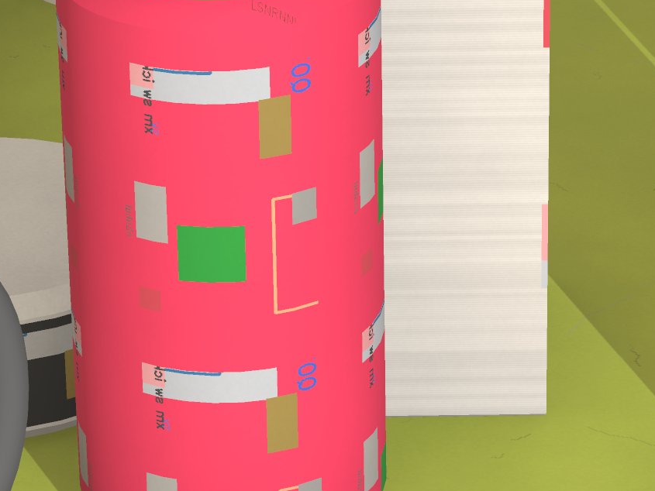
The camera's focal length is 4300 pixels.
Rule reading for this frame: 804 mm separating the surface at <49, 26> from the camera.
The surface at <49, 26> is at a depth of 804 mm.
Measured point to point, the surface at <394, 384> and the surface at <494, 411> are 16 mm apart.
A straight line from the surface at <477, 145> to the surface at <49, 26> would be 173 mm long.
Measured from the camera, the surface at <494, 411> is 672 mm away.
